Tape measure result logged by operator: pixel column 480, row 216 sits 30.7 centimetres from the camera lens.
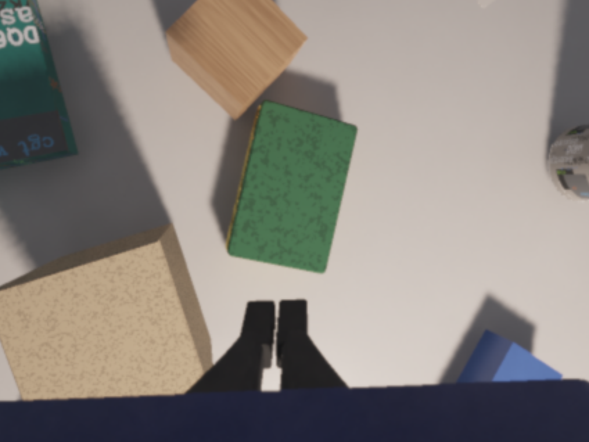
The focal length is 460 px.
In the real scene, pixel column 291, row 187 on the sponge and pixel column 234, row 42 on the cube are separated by 8 centimetres, point to point.
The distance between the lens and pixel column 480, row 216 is 30.7 centimetres.
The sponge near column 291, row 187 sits 25.4 centimetres from the camera.
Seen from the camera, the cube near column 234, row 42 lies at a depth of 22.1 centimetres.
